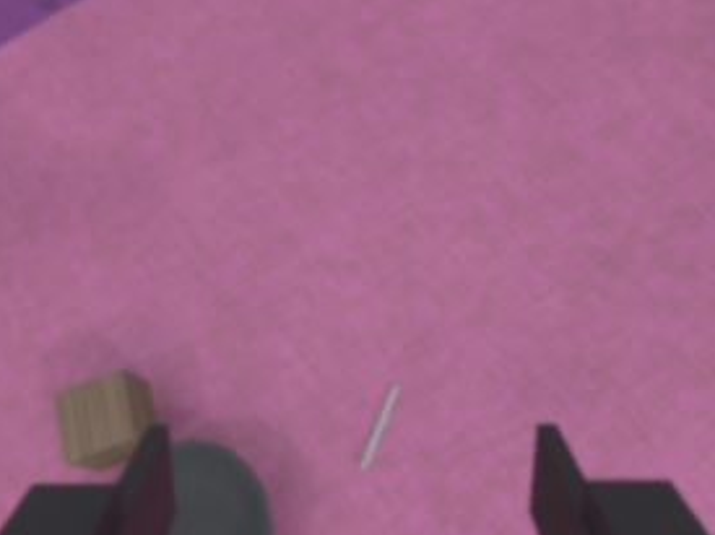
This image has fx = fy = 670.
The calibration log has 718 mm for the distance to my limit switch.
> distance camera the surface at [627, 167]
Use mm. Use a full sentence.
The depth at the surface at [627, 167] is 341 mm.
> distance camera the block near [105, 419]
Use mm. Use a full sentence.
In camera coordinates, the block near [105, 419] has a depth of 296 mm.
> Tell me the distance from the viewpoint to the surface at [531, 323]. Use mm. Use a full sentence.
In camera coordinates, the surface at [531, 323] has a depth of 318 mm.
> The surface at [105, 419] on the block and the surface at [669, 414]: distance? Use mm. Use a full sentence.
The 3D distance between the surface at [105, 419] on the block and the surface at [669, 414] comes to 246 mm.
